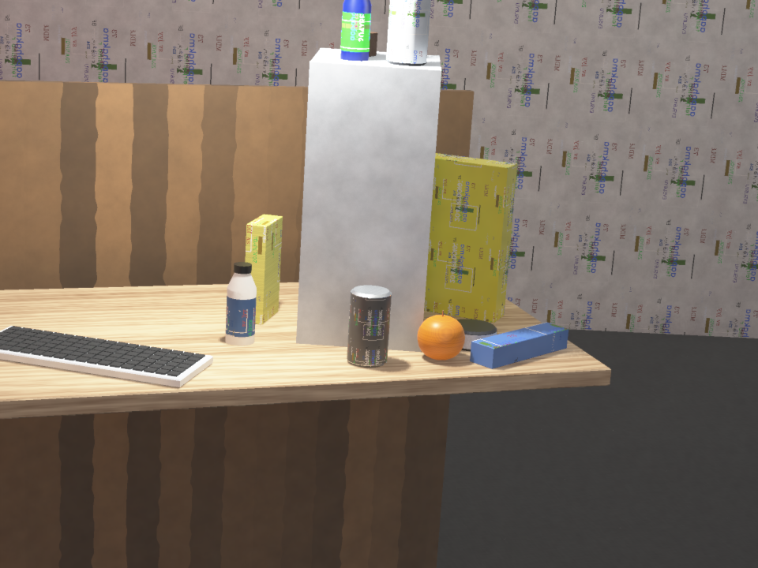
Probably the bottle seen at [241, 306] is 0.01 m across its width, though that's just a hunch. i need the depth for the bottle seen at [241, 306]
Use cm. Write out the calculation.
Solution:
True span ≈ 4.7 cm
Edge pixels: (227, 303), (255, 304)
Span in pixels = √((255 - 227)² + (304 - 303)²) = 28 px
Focal length ≈ 1390 px
Distance from the camera = focal length × true span / span in pixels = 1390 × 4.7 / 28 = 233.3 cm
